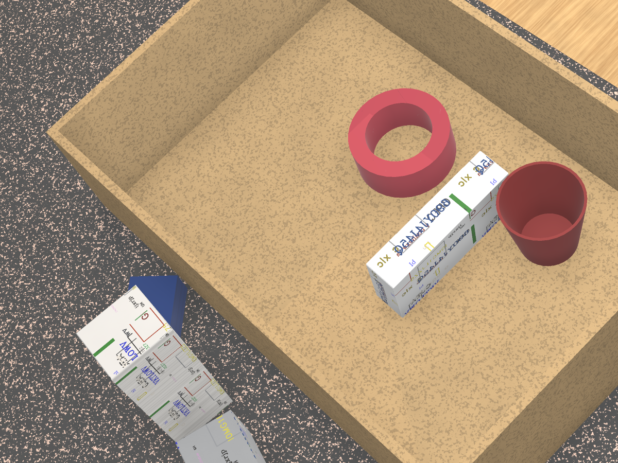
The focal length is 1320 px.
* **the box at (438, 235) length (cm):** 19
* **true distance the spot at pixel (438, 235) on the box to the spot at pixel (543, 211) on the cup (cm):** 15
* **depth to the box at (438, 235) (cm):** 135
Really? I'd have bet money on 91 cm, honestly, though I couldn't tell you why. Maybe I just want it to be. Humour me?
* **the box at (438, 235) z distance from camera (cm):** 135
